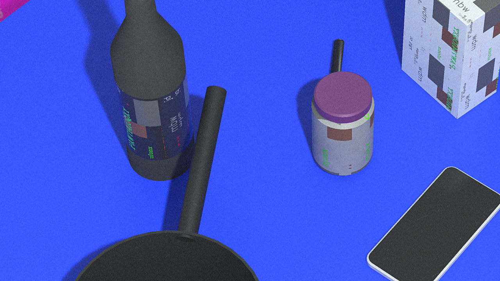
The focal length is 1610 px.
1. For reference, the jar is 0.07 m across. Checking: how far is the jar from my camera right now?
1.81 m.
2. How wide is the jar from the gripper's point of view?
0.07 m.
